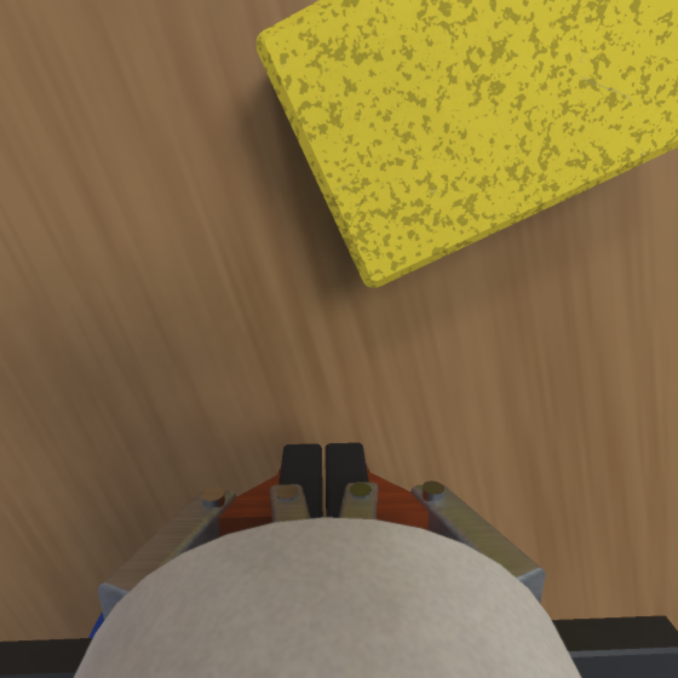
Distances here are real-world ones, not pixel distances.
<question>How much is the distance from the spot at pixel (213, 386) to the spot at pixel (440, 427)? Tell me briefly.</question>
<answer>Looks like 3 inches.</answer>
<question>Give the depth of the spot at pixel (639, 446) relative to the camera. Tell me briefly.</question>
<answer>That's 6.6 inches.</answer>
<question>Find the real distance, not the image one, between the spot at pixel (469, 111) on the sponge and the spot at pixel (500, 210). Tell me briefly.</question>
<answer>They're about 0.9 inches apart.</answer>
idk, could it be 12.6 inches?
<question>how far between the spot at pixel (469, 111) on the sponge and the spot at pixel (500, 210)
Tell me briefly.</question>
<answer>About 0.9 inches.</answer>
